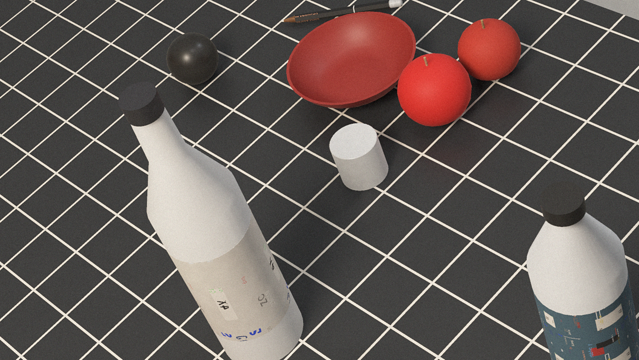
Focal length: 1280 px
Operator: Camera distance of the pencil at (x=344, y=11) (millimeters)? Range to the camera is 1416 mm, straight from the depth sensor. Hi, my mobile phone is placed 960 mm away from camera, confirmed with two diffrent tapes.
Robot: 1416 mm.
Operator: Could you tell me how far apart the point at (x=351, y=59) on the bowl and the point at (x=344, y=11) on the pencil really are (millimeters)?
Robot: Approximately 79 mm.
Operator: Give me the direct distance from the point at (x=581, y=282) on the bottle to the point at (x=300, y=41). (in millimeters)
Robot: Approximately 554 mm.
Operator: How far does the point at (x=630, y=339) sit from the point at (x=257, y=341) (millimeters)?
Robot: Approximately 322 mm.
